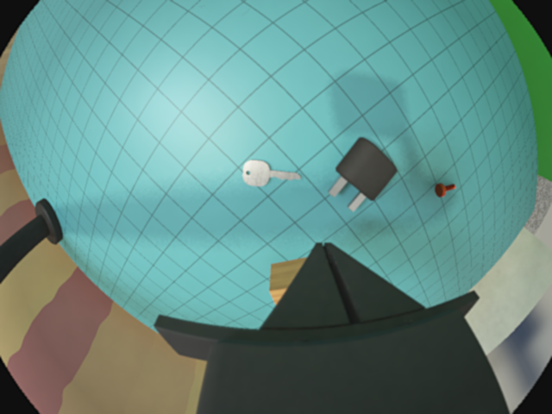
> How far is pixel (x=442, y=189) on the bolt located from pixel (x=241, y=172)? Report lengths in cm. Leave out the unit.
19
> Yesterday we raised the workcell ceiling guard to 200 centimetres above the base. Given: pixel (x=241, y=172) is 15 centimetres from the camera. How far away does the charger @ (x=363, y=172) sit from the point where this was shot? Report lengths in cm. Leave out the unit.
12.3
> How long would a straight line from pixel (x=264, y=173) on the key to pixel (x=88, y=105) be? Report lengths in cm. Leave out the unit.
20.9
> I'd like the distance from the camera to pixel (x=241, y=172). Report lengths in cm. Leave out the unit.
15
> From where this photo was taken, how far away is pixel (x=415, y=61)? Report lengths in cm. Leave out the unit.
10.2
